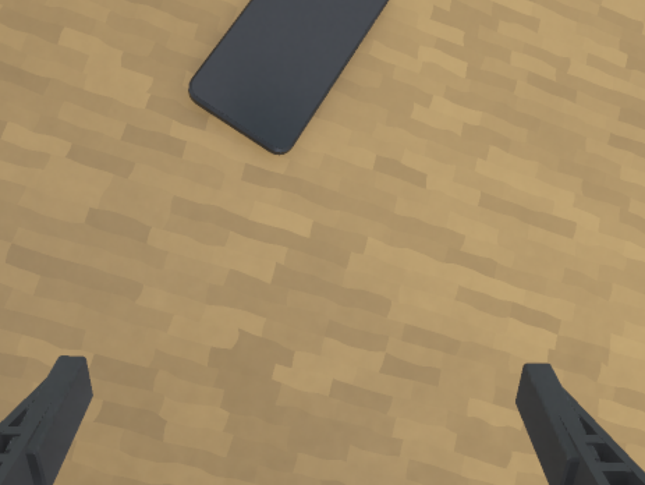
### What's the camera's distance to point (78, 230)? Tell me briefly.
Roughly 34.6 cm.

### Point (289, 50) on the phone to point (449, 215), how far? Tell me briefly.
Around 14.6 cm.

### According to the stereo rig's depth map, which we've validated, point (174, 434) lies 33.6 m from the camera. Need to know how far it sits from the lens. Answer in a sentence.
Roughly 33.6 cm. The 33.6 m figure must have the wrong number or unit.

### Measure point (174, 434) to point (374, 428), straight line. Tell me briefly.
Somewhere around 11.3 cm.

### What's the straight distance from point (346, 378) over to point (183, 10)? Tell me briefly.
Around 24.8 cm.

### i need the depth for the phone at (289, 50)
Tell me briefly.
Close to 39.1 cm.

